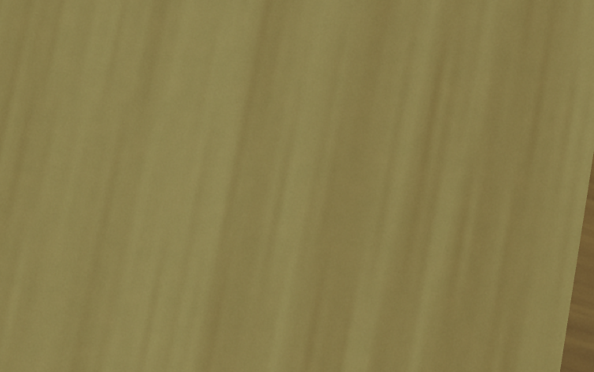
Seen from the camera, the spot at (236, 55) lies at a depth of 467 mm.
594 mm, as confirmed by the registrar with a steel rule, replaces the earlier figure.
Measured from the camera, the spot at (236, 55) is 594 mm away.
